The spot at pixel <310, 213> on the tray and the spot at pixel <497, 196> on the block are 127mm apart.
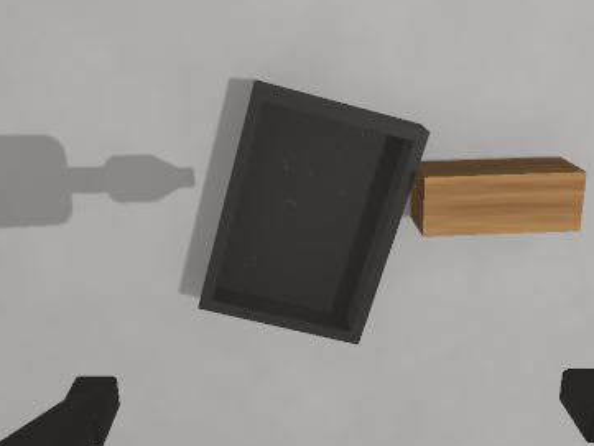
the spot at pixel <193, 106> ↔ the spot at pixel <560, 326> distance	320mm
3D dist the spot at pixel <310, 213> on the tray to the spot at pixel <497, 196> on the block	127mm
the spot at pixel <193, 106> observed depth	448mm
